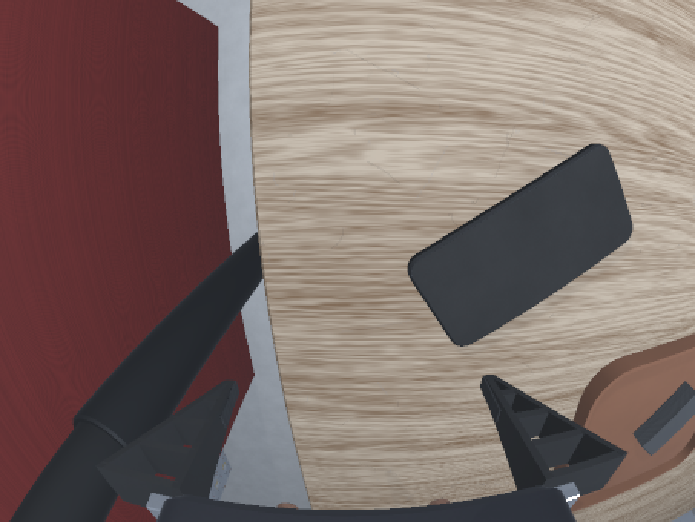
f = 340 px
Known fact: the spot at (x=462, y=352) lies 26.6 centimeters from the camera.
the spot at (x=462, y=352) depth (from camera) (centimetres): 26.6
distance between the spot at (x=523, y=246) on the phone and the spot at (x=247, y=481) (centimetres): 221.4
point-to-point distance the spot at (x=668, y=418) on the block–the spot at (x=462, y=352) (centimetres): 32.8
